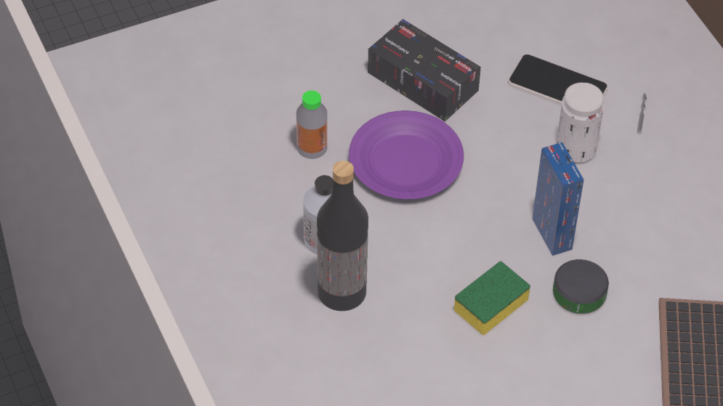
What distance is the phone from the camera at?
3.24 meters
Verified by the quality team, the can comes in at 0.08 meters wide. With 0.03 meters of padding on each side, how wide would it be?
0.14 meters
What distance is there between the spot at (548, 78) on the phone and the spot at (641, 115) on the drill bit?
0.16 meters
